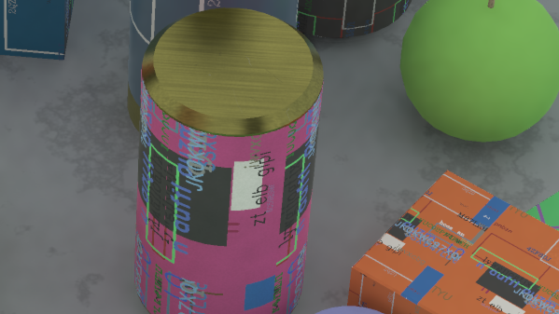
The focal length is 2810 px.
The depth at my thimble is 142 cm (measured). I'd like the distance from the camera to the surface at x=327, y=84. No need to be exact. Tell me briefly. Roughly 118 cm from the viewpoint.
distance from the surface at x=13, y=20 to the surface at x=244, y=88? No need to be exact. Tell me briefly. It's about 19 cm.
